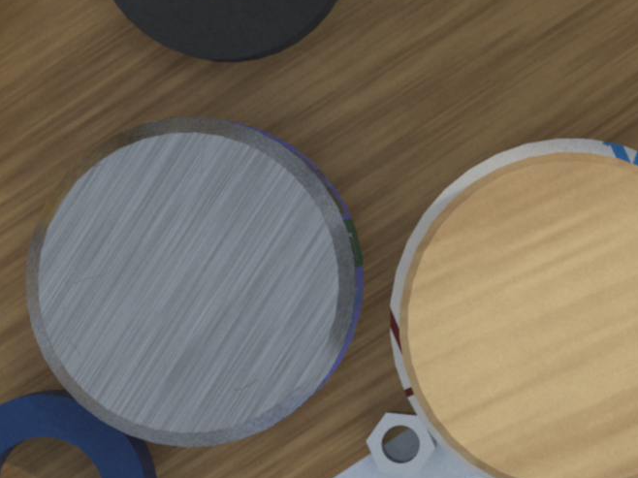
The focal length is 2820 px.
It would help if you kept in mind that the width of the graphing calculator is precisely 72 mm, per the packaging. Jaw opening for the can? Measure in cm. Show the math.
Depth ~ 72.5 cm
Edge pixels: (26, 282), (363, 282)
Span in the image = 363 - 26 = 337 px
True span = depth * span in the image / focal length = 72.5 * 337 / 2820 = 8.7 cm
